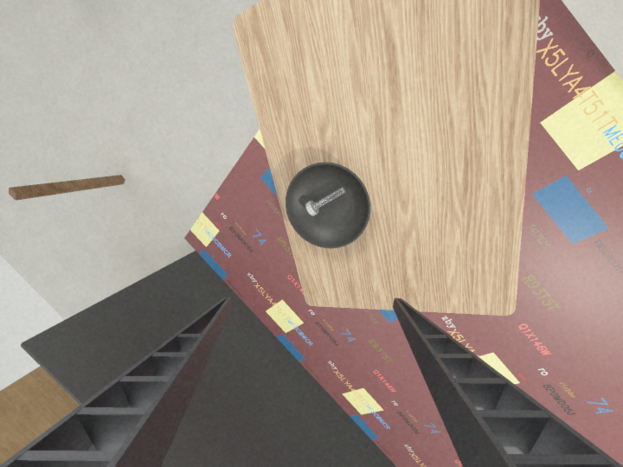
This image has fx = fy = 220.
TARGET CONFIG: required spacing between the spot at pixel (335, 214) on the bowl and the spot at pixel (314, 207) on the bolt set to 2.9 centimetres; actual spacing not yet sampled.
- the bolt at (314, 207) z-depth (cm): 35
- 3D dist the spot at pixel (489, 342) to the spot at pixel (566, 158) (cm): 28.2
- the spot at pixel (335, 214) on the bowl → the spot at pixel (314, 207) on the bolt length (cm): 3.7
